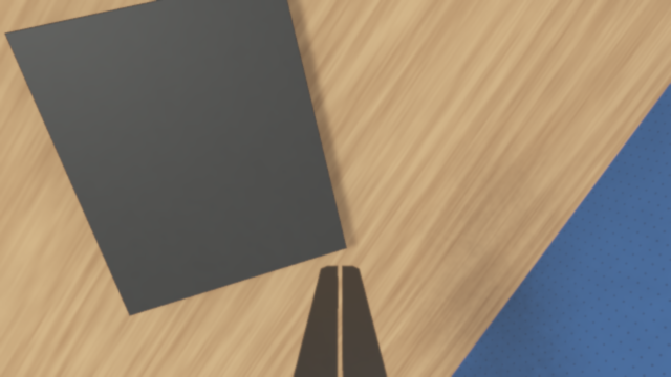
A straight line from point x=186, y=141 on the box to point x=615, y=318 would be 0.531 m long.
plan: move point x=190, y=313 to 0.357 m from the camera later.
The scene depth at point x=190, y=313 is 0.373 m.
